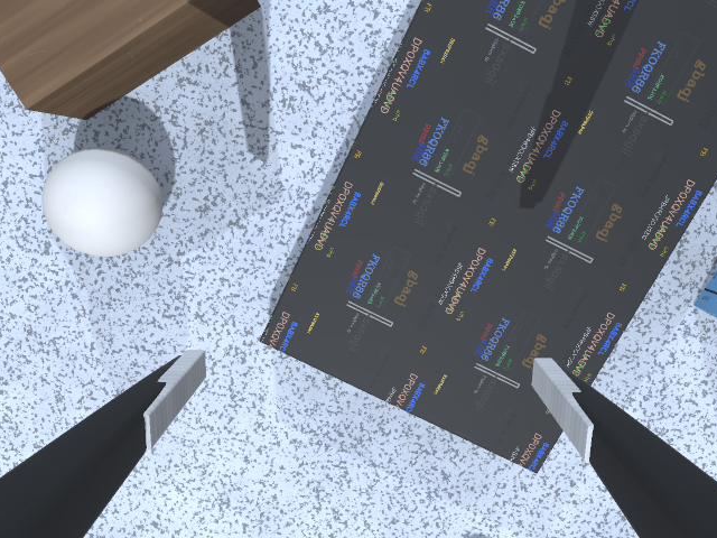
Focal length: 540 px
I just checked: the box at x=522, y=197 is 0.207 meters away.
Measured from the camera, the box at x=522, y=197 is 0.207 meters away.
